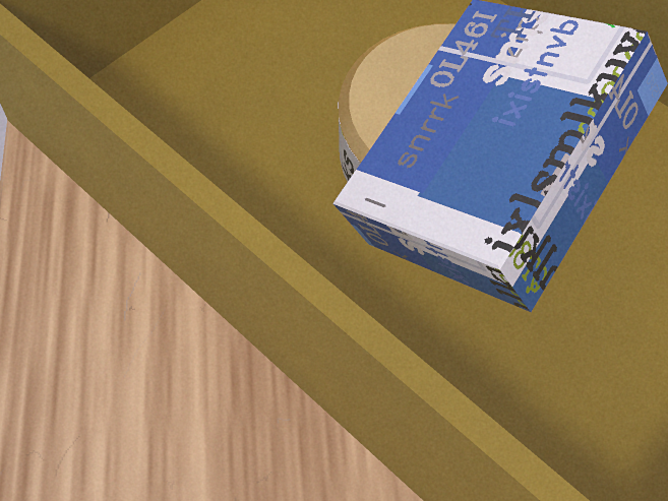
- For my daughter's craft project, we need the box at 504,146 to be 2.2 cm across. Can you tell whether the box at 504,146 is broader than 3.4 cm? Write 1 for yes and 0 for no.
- 1
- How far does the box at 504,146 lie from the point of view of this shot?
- Approx. 31.7 cm.
